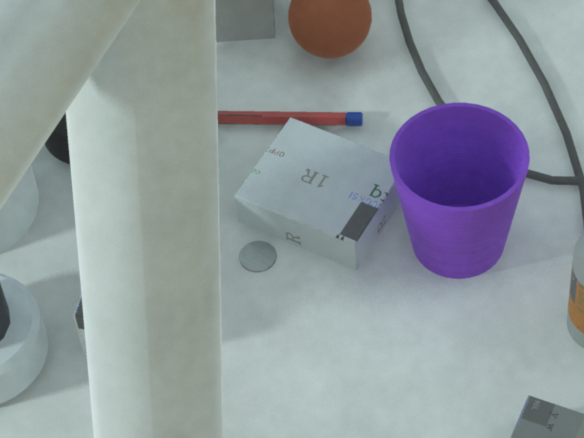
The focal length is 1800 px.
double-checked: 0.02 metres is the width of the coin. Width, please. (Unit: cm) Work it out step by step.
Physical span = 2.0 cm (your figure)
Answer: 2.0 cm
